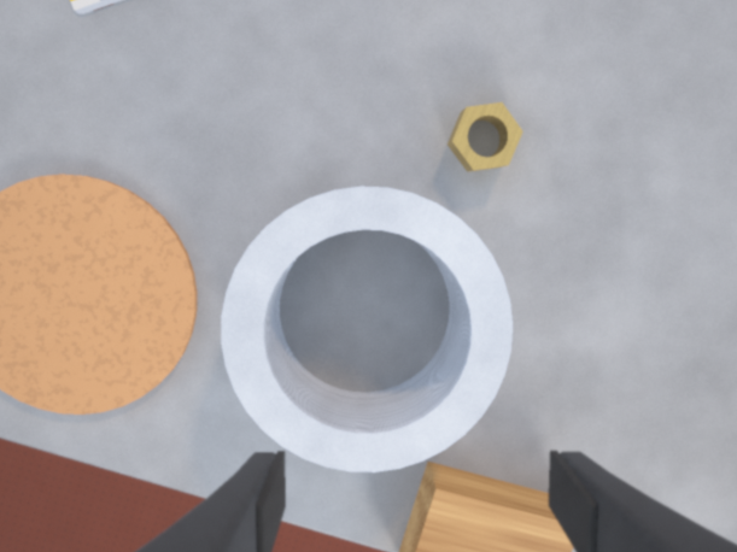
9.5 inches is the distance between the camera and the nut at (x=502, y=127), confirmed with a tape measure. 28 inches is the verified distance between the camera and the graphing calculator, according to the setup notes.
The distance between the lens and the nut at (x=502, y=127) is 9.5 inches.
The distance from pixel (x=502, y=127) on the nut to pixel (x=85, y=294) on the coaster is 7.5 inches.
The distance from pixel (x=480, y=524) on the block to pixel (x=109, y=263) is 7.6 inches.
